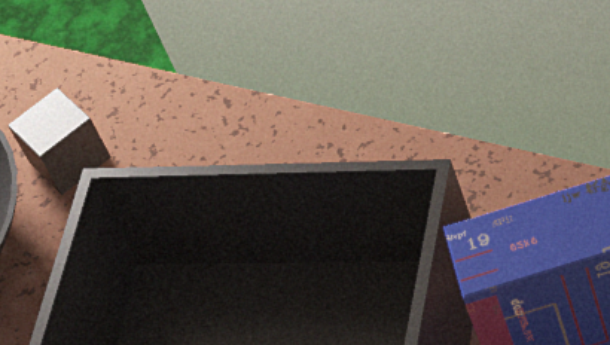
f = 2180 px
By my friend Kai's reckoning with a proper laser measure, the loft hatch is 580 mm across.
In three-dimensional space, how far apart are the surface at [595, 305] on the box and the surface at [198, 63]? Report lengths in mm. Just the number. 992
